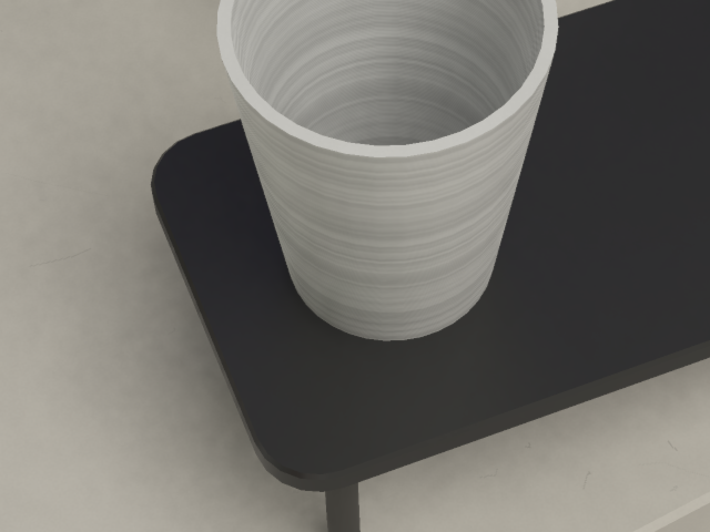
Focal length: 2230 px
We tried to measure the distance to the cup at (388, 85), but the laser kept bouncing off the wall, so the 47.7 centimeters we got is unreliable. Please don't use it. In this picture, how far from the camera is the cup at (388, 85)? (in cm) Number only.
54.7
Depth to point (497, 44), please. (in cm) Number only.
51.8
